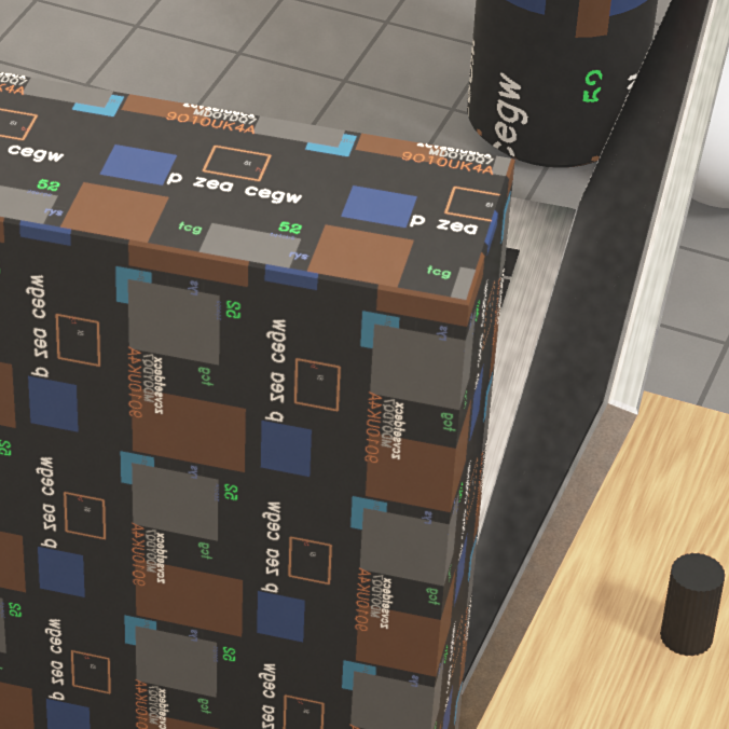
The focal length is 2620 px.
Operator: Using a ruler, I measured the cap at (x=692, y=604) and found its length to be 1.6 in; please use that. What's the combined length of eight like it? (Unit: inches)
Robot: 12.8 in.
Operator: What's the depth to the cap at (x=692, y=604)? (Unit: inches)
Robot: Approximately 39.1 in.
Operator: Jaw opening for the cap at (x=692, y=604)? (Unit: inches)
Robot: Approximately 0.8 in.
